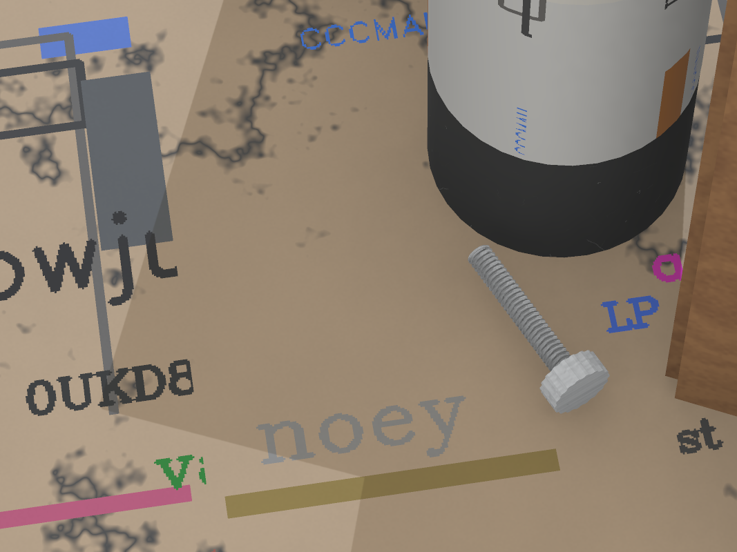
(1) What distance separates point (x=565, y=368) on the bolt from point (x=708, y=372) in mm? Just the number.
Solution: 31
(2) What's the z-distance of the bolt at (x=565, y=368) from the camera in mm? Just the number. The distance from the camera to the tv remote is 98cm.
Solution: 616
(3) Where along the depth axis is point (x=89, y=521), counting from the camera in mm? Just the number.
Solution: 615
